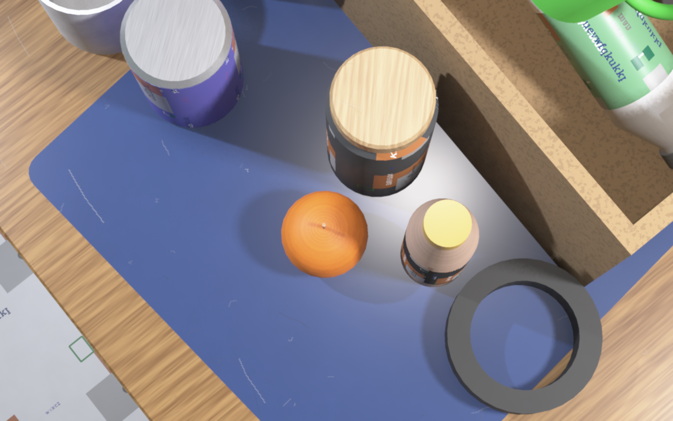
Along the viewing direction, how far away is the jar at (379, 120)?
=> 0.791m
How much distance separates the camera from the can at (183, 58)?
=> 0.834m
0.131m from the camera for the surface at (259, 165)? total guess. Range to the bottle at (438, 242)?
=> 0.793m
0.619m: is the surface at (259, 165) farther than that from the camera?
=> yep
